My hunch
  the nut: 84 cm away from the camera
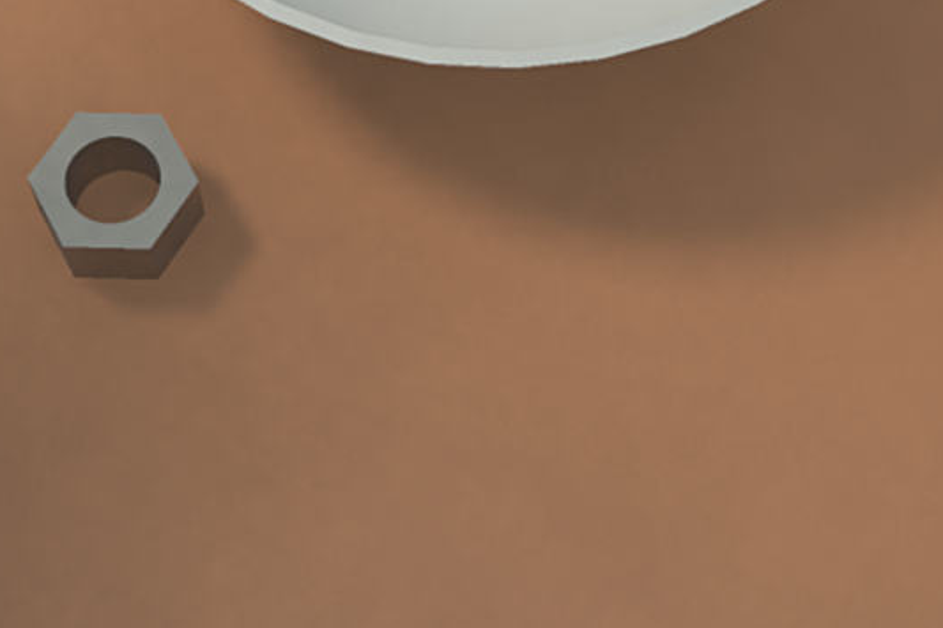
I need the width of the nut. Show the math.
Distance from the camera: about 37.3 cm
Endpoints: (50, 230), (186, 162)
Span in the image = sqrt((186 - 50)^2 + (230 - 162)^2) = 152 px
Focal length: about 2180 px
Physical span = distance from the camera * span in the image / focal length = 37.3 * 152 / 2180 = 2.6 cm
